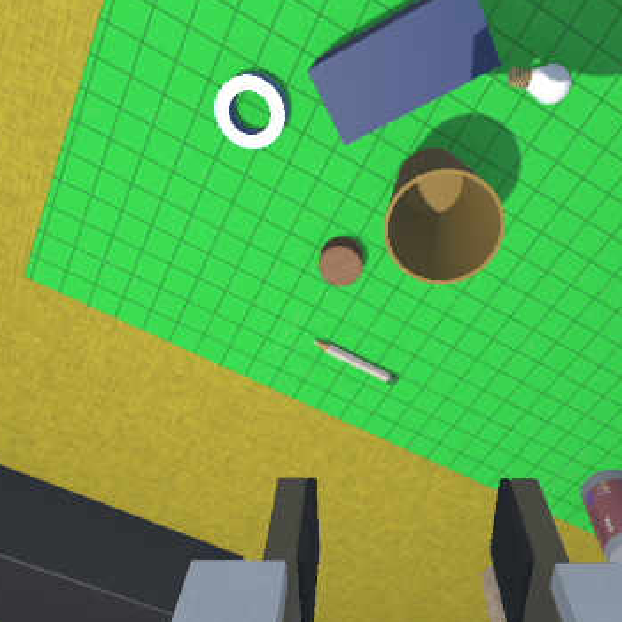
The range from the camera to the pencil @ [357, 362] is 56.7 cm.
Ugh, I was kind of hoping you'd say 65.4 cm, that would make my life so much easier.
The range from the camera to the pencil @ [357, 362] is 56.7 cm.
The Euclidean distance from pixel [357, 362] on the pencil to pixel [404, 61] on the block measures 28.3 cm.
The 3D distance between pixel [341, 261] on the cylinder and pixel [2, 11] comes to 91.7 cm.
